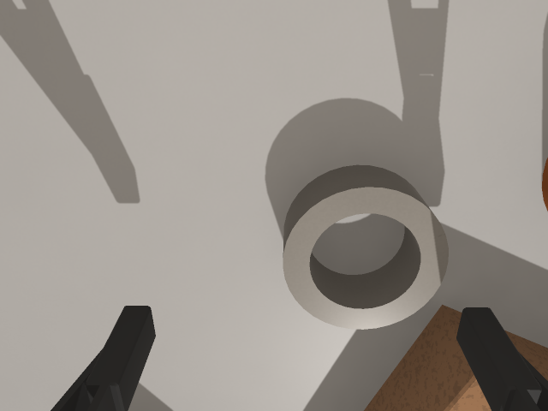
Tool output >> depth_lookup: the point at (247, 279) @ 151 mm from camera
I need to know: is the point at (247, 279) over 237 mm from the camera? no
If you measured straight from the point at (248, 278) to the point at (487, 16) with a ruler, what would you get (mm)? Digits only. 107
